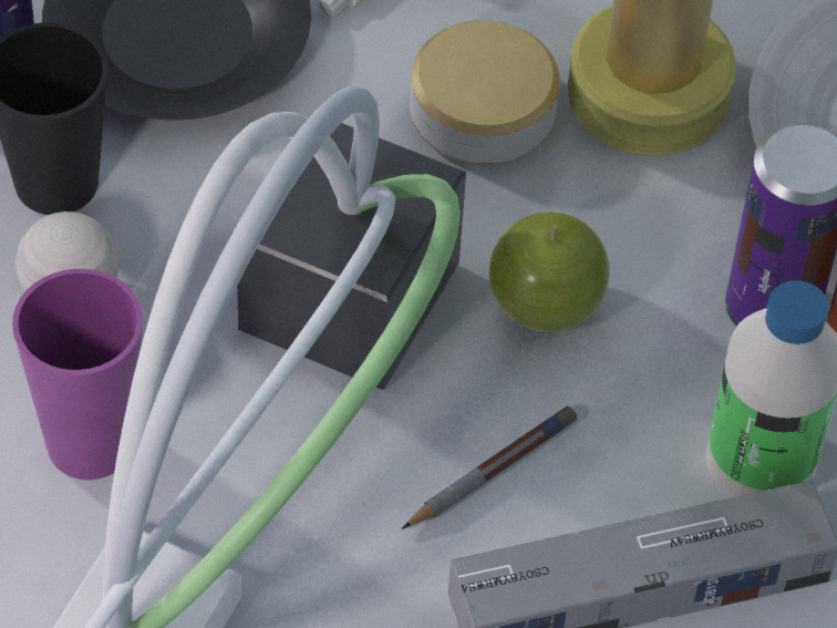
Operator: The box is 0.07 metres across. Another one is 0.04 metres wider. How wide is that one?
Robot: Going by the figure you gave, it's 0.11 metres.
